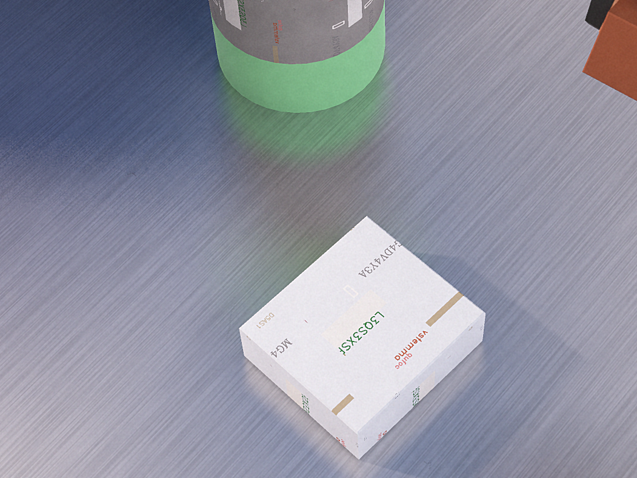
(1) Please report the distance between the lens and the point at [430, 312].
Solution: 663 mm
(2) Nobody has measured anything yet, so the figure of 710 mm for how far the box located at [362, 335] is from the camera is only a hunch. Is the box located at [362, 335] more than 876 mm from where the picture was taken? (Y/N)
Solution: N
